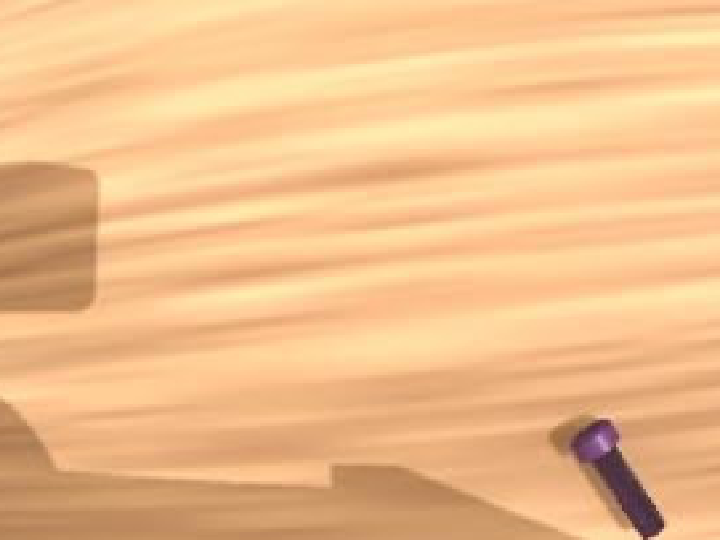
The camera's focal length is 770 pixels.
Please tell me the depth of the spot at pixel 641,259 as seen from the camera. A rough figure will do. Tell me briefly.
Estimated at 14 centimetres.
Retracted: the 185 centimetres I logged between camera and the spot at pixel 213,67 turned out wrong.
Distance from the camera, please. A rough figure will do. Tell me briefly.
About 16 centimetres from the camera.
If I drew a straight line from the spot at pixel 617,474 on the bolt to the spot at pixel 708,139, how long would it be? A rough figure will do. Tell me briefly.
Somewhere around 7 centimetres.
